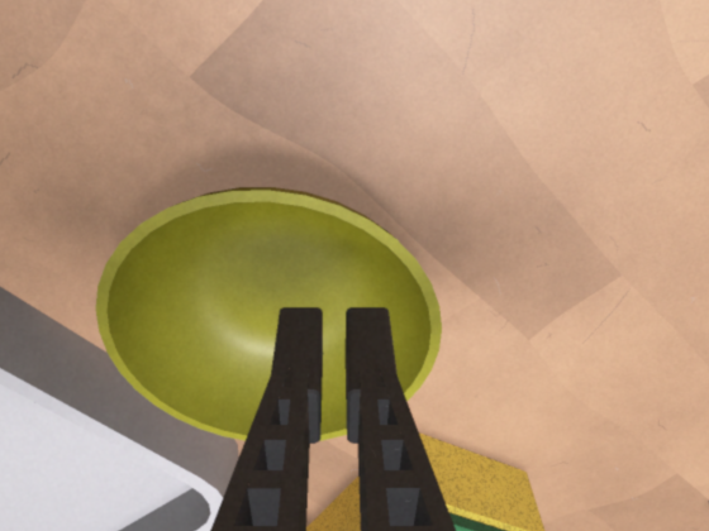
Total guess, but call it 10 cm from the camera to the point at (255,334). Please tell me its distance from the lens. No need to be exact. 18 cm
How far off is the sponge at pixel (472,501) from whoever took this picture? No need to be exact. 20 cm
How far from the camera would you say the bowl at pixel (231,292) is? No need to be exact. 17 cm
